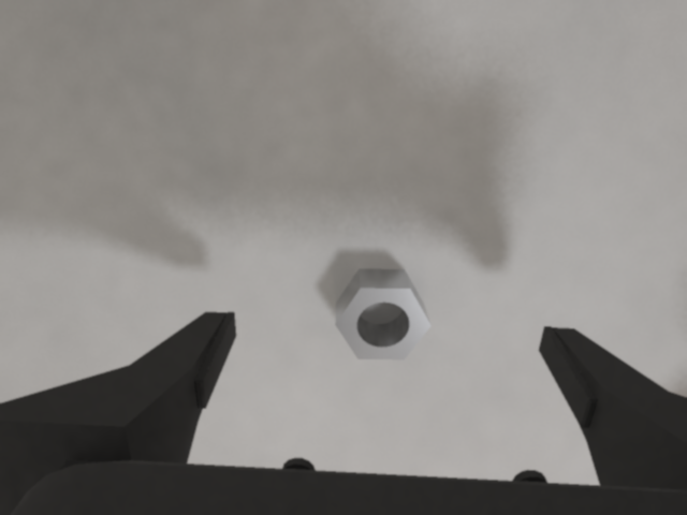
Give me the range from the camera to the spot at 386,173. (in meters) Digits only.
0.145

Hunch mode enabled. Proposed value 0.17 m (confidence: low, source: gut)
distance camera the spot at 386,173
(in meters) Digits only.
0.145

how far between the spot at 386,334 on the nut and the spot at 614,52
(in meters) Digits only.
0.104

